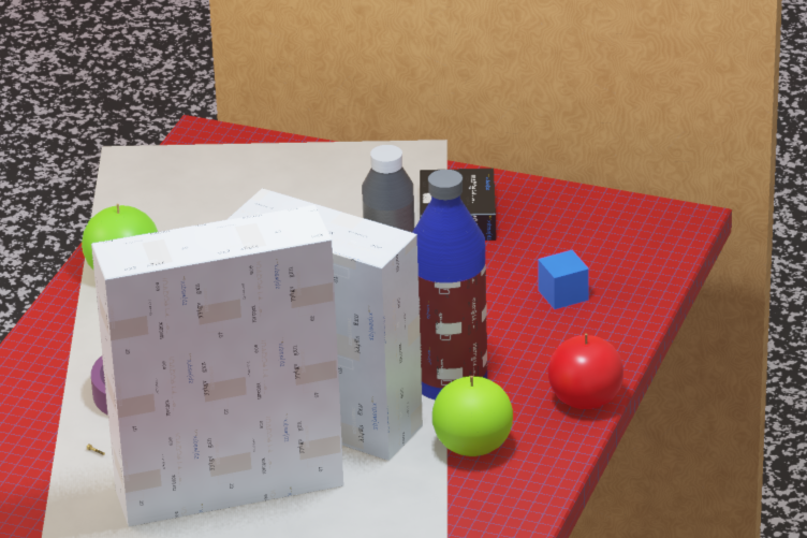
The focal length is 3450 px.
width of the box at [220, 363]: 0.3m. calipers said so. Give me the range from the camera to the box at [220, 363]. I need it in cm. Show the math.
Real span: about 30.0 cm, as given
Endpoints: (104, 377), (337, 354)
Apparent span = sqrt((337 - 104)^2 + (377 - 354)^2) = 234 px
Depth = focal length * real span / apparent span = 3450 * 30.0 / 234 = 442.3 cm
